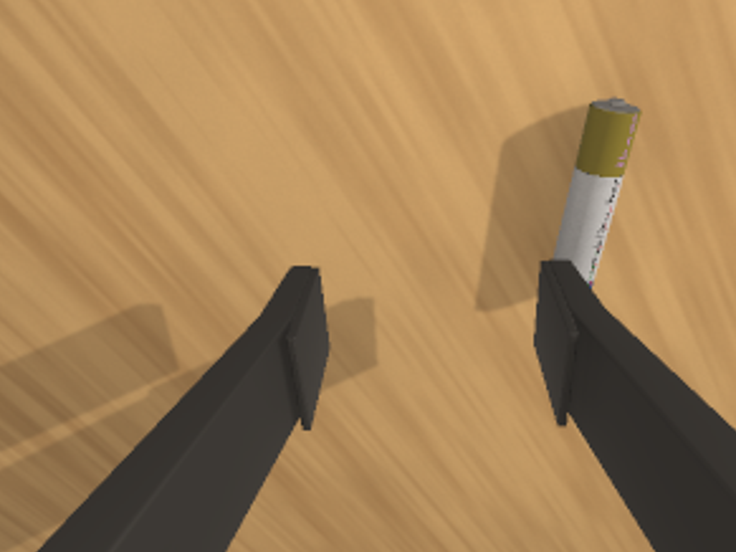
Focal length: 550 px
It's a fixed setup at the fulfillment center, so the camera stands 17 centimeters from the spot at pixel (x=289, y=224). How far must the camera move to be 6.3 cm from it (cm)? 10.7 cm
